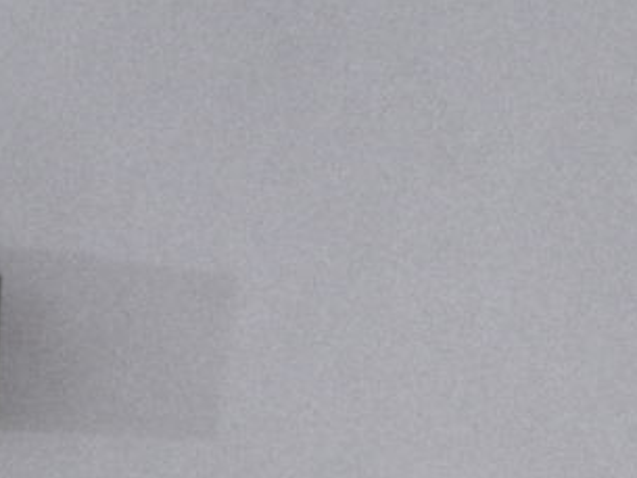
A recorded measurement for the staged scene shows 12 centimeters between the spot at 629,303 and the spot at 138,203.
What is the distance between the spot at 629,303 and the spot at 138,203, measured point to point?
12 centimeters

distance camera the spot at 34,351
Roughly 26 centimeters

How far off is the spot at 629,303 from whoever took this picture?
Roughly 25.9 centimeters

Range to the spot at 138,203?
Roughly 24.5 centimeters

